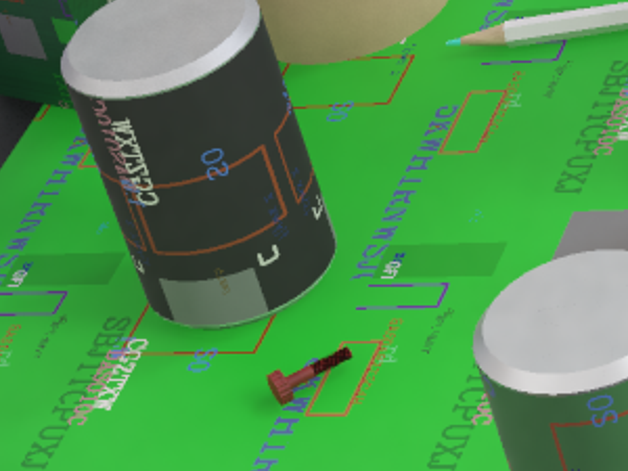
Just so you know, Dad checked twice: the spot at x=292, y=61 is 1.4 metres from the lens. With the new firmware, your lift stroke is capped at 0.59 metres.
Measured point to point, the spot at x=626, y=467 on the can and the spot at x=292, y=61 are 0.45 metres apart.
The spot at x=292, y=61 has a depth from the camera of 1.4 metres.
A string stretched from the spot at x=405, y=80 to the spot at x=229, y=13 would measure 0.16 metres.
